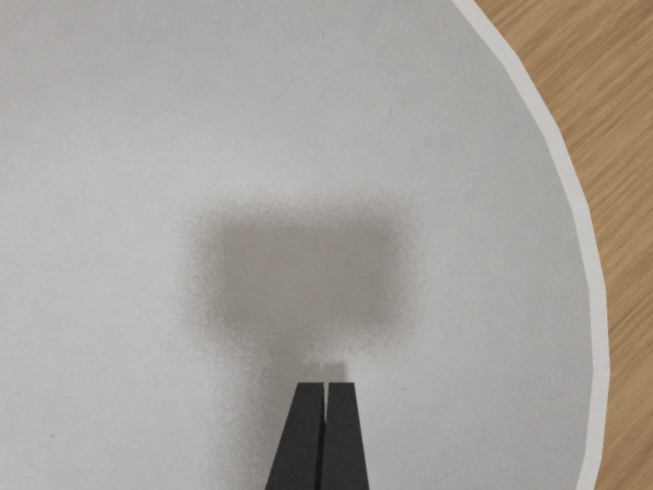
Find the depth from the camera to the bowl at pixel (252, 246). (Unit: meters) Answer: 0.117 m
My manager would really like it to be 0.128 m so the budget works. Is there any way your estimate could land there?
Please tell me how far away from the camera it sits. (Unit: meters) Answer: 0.117 m
